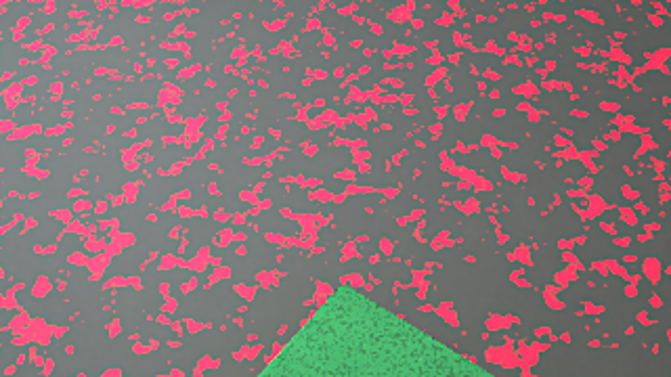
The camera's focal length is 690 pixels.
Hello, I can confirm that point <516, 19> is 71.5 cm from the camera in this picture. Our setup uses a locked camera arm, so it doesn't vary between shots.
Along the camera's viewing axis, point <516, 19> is 71.5 cm out.
